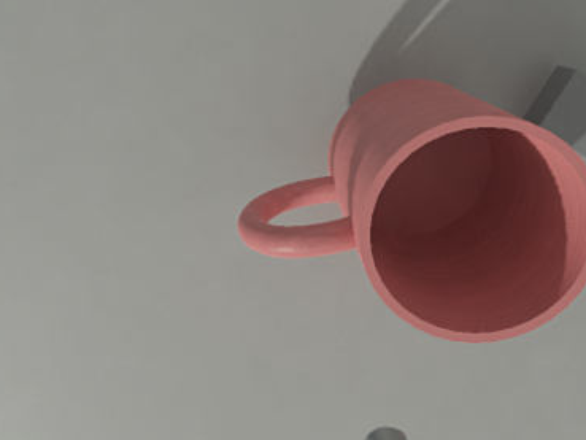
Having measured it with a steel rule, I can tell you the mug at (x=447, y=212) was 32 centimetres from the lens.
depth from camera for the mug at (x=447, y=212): The camera is 32 centimetres from the mug at (x=447, y=212).
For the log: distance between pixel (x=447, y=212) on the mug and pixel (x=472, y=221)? I get 1.4 centimetres.
